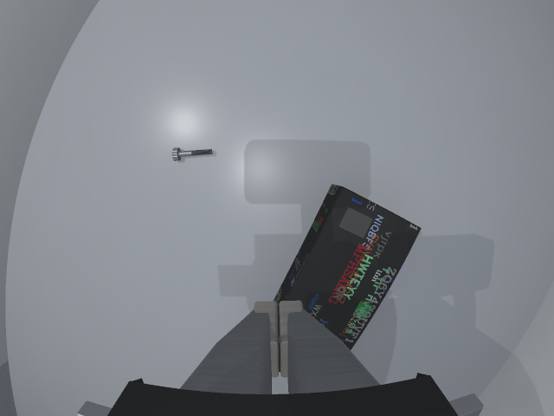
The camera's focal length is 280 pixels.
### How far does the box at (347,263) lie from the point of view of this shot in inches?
Approximately 6.8 inches

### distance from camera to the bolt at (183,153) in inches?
Approximately 7.5 inches

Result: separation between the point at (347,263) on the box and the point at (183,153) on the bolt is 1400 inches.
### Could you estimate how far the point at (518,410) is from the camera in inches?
Approximately 8.6 inches

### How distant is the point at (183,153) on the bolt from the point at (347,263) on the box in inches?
Roughly 5.3 inches. The 1400 inches figure must have the wrong number or unit.

